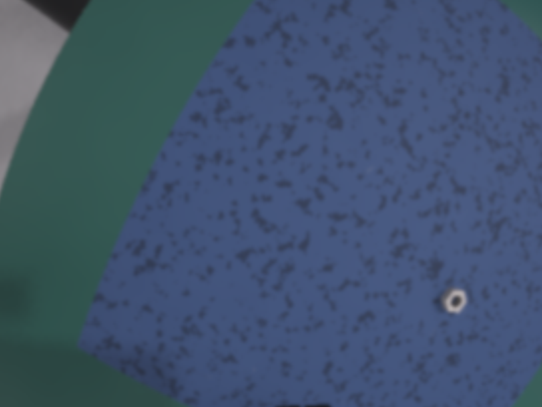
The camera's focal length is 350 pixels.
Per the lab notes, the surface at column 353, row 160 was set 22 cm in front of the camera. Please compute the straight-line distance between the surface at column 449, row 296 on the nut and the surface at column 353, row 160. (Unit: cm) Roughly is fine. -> 12
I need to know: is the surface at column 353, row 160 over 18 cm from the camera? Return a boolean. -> True
